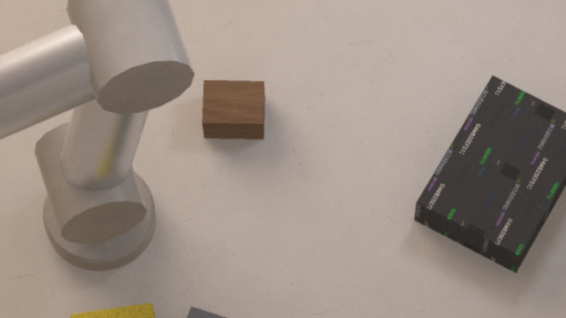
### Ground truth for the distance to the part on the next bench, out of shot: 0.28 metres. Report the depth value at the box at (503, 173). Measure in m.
2.45

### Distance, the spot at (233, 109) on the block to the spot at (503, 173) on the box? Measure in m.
0.36

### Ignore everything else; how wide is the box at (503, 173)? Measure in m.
0.16

